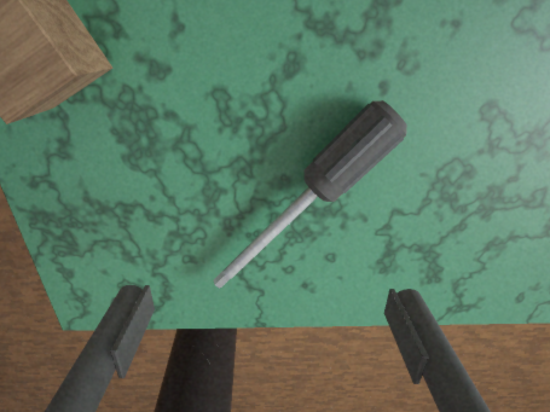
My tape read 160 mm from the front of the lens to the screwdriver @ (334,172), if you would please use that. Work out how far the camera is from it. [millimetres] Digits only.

160

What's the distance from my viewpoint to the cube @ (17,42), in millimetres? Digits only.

120

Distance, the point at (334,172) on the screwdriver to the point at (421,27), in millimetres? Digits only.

72

